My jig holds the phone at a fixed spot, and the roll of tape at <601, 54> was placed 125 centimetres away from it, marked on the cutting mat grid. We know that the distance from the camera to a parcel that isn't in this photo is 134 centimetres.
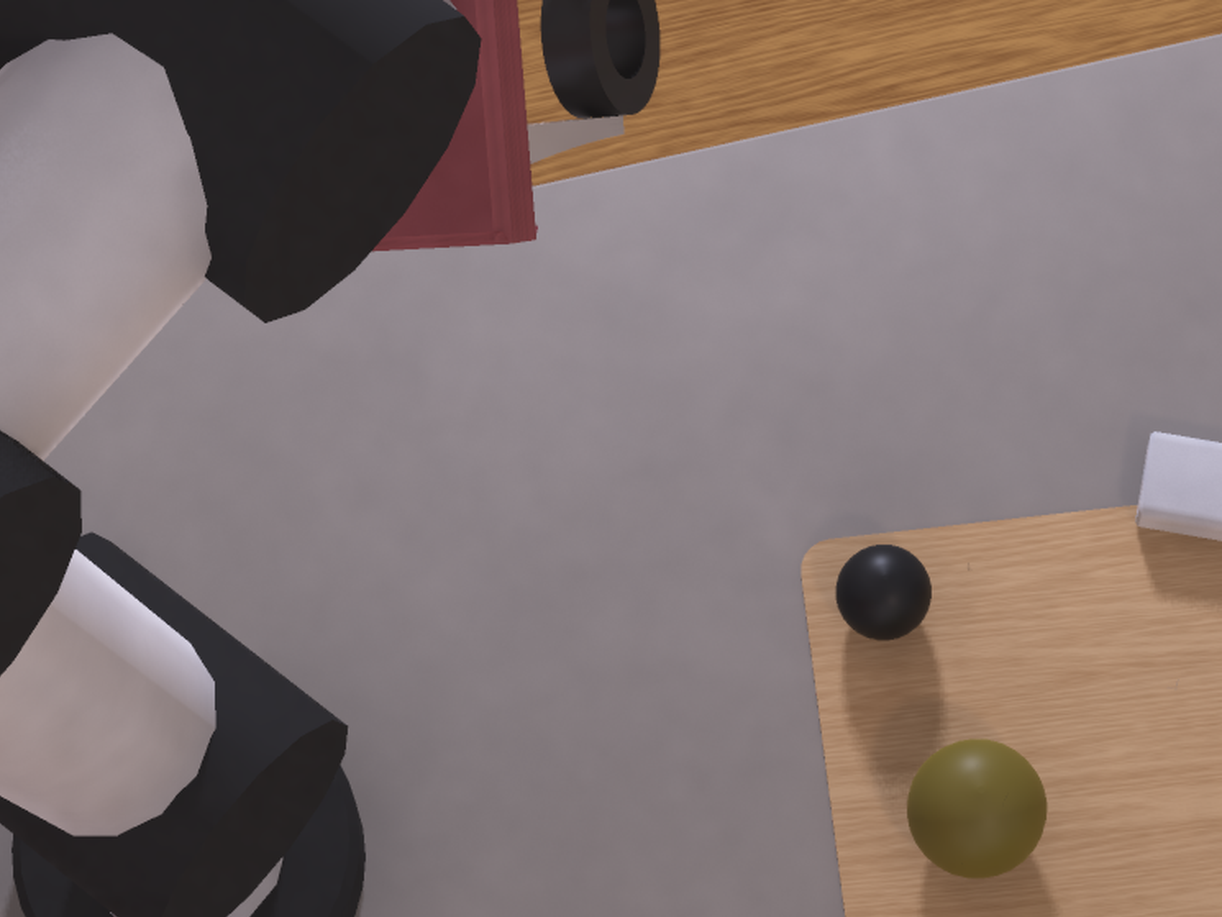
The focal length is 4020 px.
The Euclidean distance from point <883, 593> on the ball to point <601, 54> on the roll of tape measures 29 centimetres.
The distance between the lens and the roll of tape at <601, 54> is 125 centimetres.
